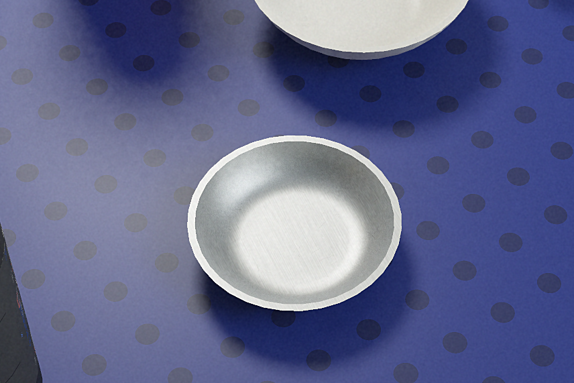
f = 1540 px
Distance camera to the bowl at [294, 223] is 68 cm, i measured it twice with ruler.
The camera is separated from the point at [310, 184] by 69 cm.
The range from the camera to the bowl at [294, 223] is 68 cm.
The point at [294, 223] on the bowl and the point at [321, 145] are 4 cm apart.
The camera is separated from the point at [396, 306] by 66 cm.
